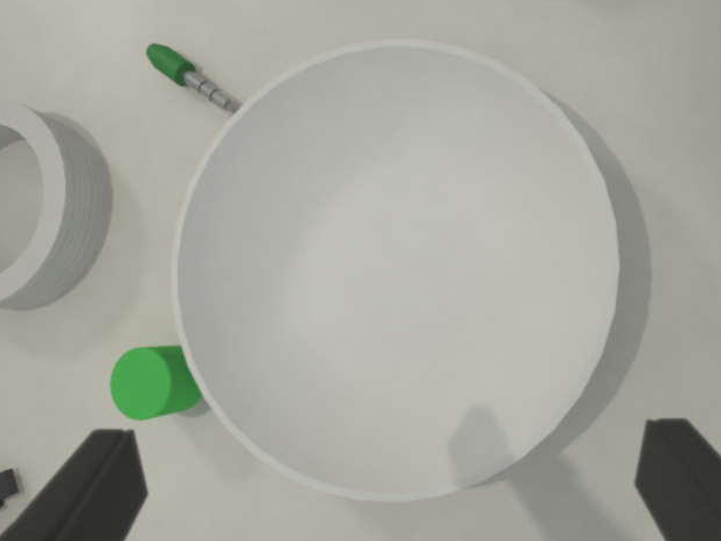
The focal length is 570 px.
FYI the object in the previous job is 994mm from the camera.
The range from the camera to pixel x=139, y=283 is 275mm.
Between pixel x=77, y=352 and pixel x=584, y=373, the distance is 232mm.
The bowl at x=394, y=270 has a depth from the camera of 233mm.
